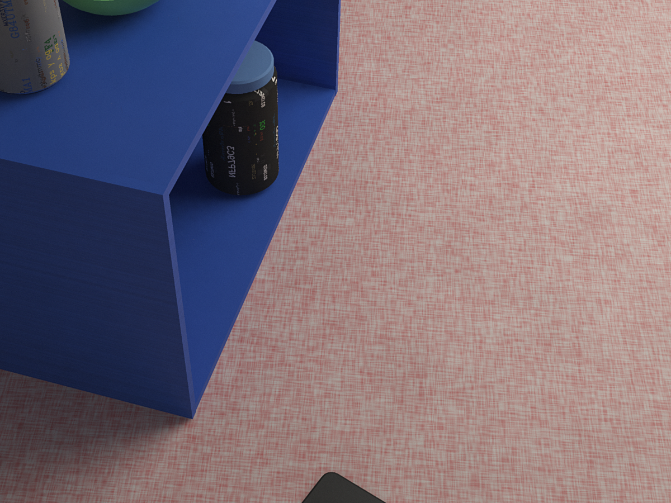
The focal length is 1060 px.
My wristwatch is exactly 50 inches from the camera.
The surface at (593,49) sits 51 inches from the camera.
